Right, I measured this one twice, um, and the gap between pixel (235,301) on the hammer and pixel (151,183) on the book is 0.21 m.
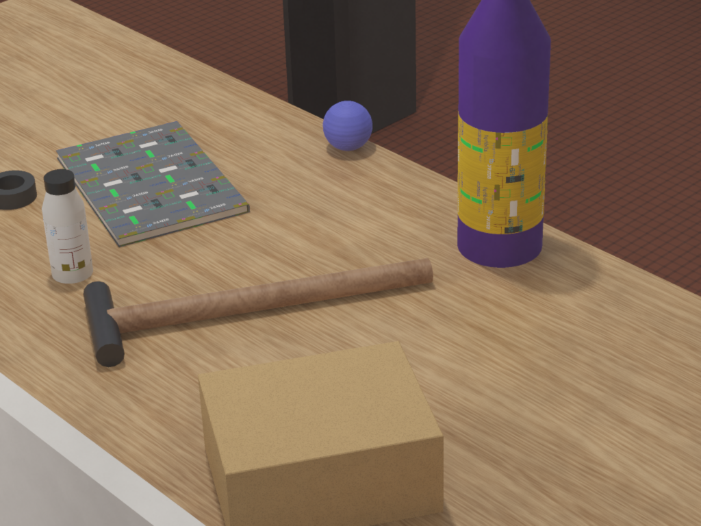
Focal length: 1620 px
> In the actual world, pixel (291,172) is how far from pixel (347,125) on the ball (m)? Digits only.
0.06
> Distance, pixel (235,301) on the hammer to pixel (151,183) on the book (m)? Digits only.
0.21
